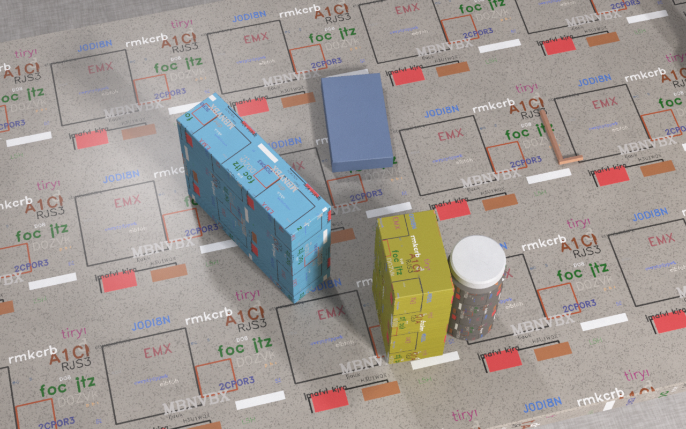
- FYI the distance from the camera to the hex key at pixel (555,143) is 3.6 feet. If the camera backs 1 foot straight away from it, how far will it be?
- 4.6 feet
